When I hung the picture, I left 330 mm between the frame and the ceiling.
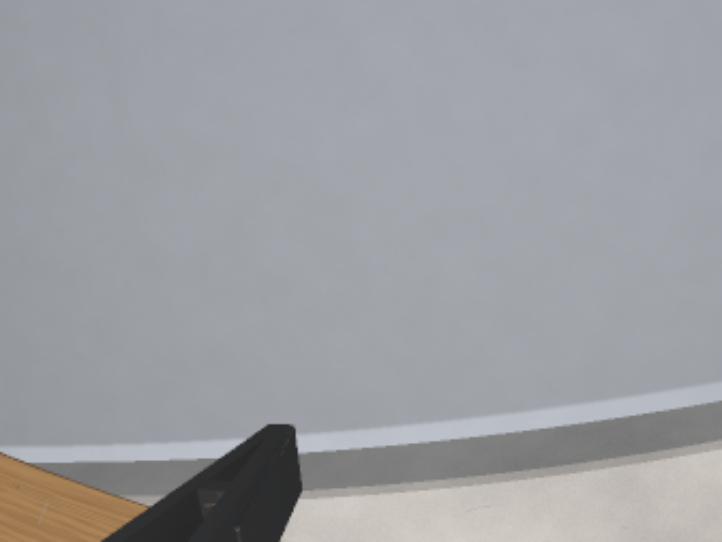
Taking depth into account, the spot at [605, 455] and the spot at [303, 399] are 906 mm apart.
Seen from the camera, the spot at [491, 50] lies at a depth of 895 mm.
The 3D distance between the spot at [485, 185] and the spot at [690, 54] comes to 326 mm.
